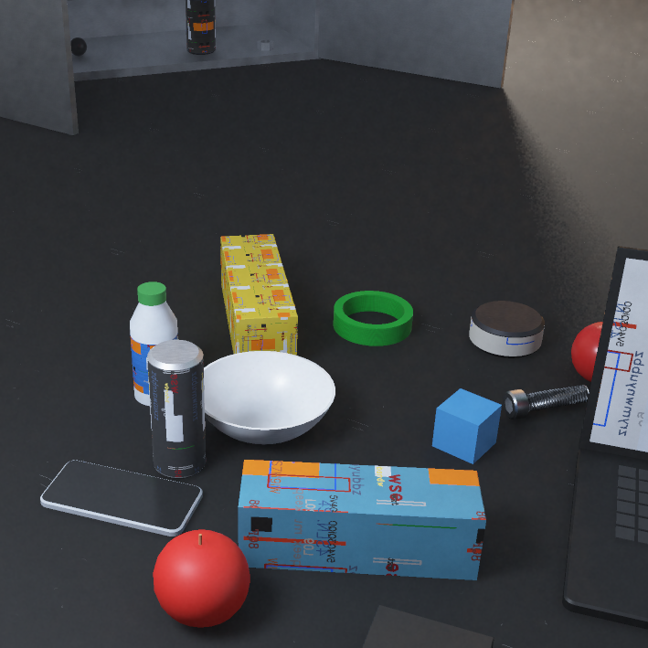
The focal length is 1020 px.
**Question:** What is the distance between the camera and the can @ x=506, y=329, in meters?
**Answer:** 1.189

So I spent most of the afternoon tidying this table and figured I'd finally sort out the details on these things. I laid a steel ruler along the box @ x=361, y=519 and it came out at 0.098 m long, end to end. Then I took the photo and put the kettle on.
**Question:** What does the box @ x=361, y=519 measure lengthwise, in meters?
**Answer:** 0.098

